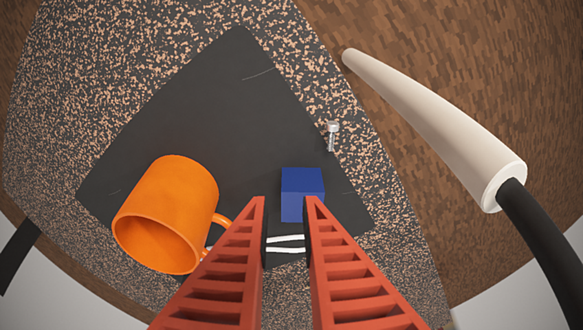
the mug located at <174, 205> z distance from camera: 177 mm.
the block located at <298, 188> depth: 207 mm.
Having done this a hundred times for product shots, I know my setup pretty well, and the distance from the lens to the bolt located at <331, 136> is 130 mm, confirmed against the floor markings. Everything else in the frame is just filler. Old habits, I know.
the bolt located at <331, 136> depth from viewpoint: 130 mm.
